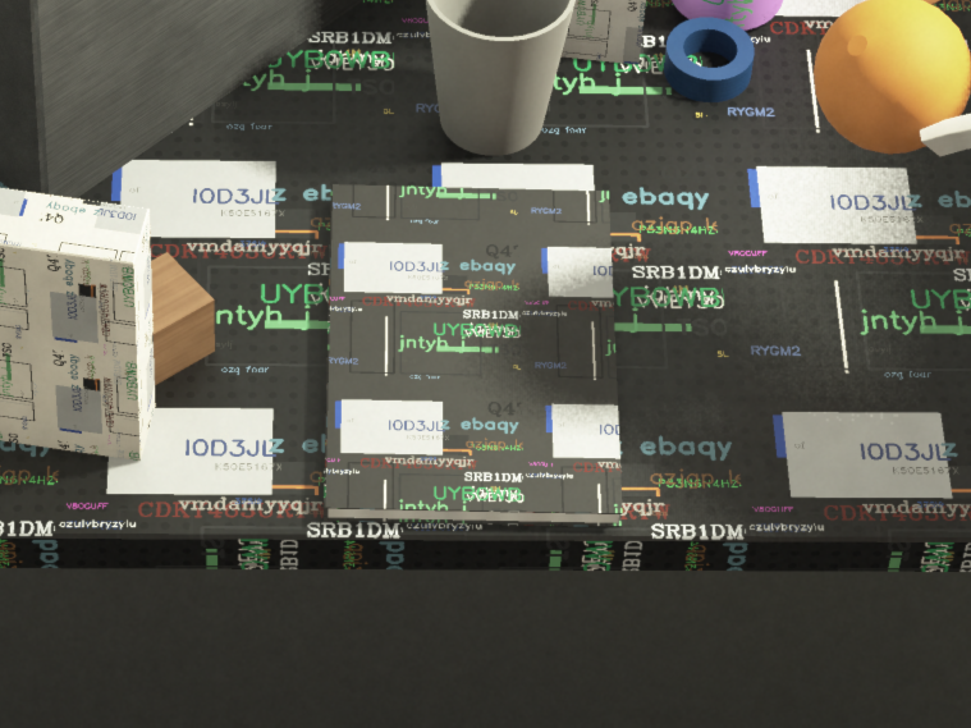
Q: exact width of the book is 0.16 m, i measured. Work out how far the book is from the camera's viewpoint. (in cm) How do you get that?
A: True size ≈ 16.0 cm (given)
Endpoints: (328, 352), (615, 358)
Size in the image = sqrt((615 - 328)^2 + (358 - 352)^2) = 287 px
Focal length ≈ 3800 px
Distance = focal length * true size / size in the image = 3800 * 16.0 / 287 = 211.8 cm
